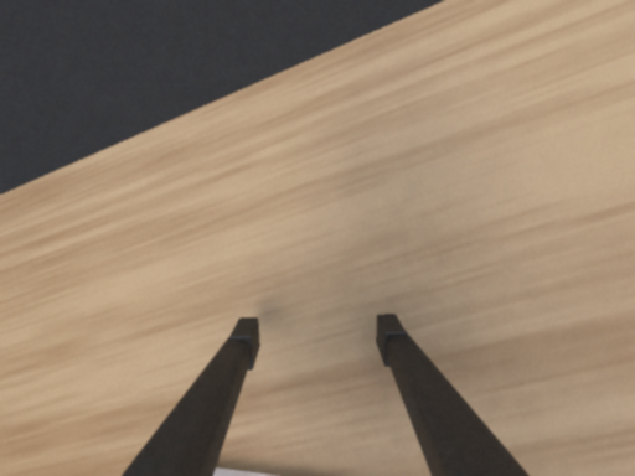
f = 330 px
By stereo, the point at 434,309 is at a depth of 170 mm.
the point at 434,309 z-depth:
170 mm
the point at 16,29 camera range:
1500 mm
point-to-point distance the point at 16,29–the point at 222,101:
2007 mm
